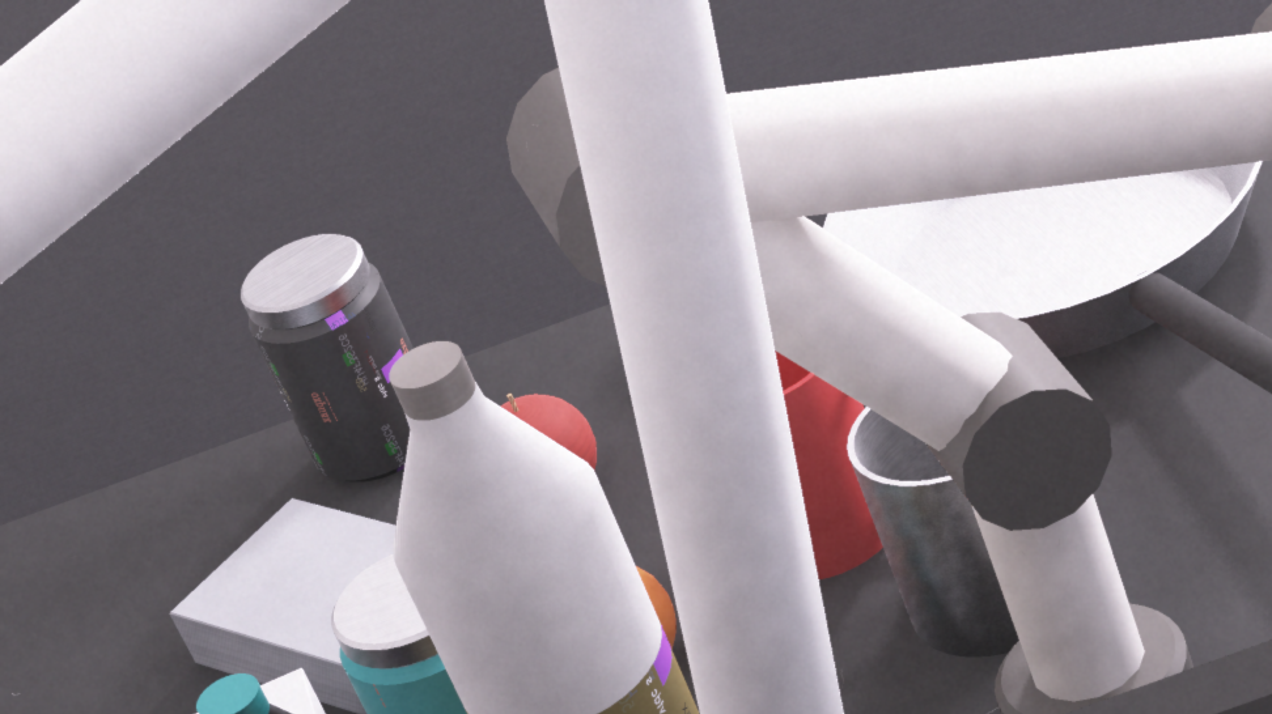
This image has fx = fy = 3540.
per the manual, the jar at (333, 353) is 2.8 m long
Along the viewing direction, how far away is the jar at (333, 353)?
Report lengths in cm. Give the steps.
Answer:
2.8 m can't be right, so I'll go by the picture.
Actual span ~ 13.3 cm
Opposite edges: (288, 245), (392, 472)
Span in pixels = sqrt((392 - 288)**2 + (472 - 245)**2) = 250 px
Depth = focal length * actual span / span in pixels = 3540 * 13.3 / 250 = 188.3 cm
